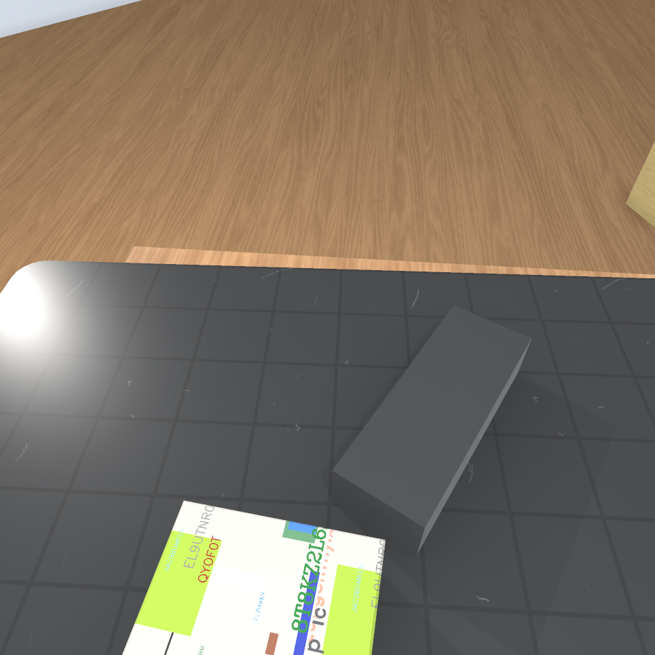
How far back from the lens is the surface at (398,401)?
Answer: ~216 mm.
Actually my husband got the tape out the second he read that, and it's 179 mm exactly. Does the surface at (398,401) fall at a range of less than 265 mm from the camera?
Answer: Yes.
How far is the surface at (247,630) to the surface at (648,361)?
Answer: ~182 mm.
